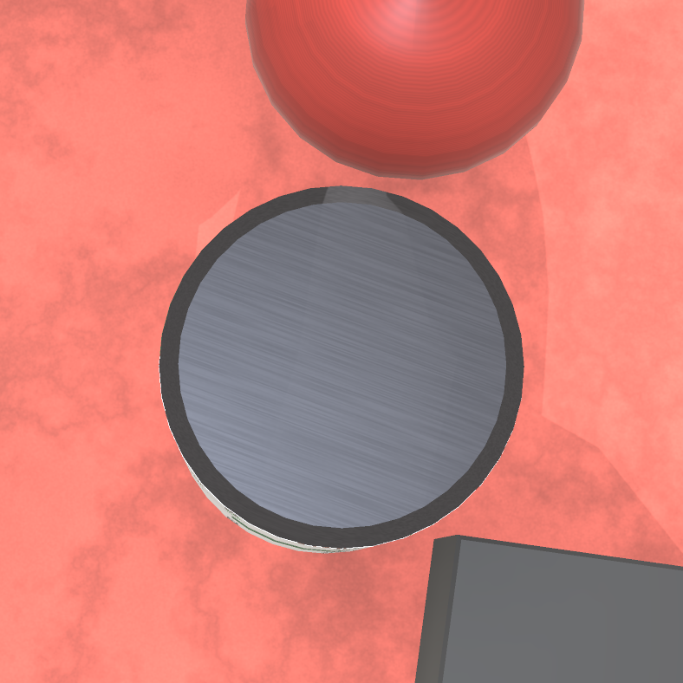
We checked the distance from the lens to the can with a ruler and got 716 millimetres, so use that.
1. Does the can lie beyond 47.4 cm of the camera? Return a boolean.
true
